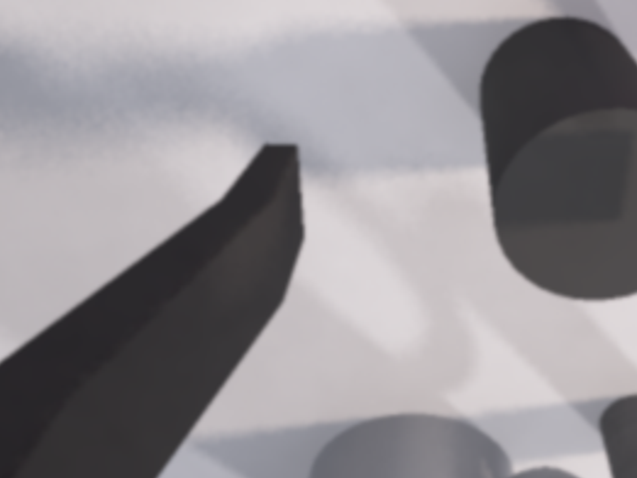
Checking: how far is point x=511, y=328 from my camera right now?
approx. 9 in
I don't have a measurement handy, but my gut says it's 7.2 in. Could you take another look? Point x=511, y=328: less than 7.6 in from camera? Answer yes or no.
no
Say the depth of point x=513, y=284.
approx. 8.6 in
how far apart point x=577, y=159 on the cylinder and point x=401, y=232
approx. 3.8 in
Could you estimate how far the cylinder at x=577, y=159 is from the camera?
approx. 4.8 in
